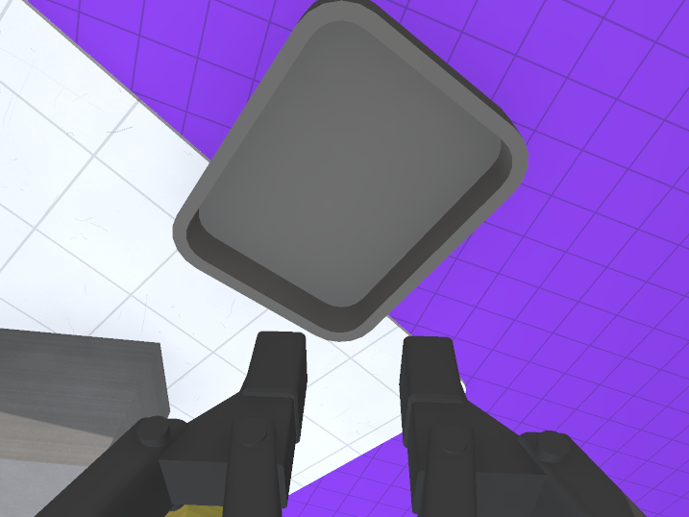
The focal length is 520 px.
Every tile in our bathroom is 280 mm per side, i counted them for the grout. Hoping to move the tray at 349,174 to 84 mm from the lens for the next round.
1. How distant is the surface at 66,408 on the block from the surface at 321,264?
116 mm
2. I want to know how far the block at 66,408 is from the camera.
205 mm
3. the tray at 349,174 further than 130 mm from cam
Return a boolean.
true
